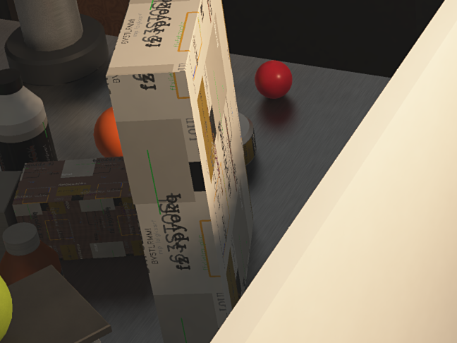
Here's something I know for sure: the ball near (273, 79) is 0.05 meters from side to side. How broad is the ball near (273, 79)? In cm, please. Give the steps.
Real size = 5.0 cm, as given
There's nothing to calculate: the width is 5.0 cm.
